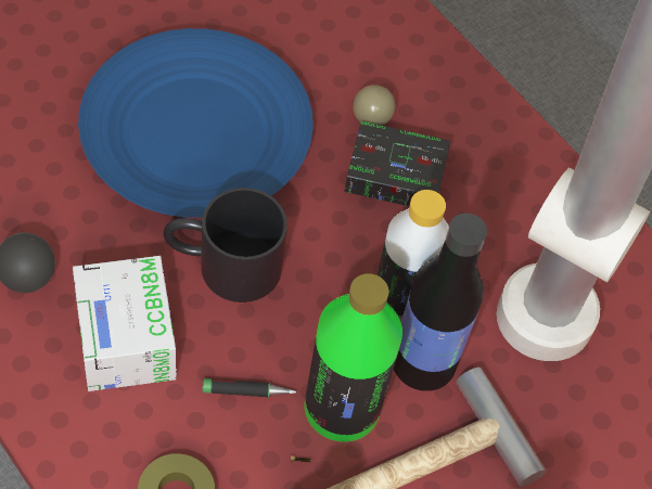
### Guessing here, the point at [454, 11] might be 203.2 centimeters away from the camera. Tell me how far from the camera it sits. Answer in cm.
239.8 cm

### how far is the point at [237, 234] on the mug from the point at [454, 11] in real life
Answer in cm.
115.4 cm

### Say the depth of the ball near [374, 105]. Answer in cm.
140.7 cm

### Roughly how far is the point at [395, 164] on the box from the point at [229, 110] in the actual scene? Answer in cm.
18.3 cm

